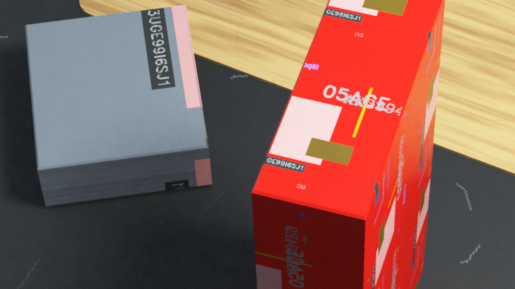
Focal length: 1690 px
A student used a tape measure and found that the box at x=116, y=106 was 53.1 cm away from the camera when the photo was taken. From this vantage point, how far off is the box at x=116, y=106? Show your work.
Depth = 53.1 cm (from the question)
So the depth is 53.1 cm.
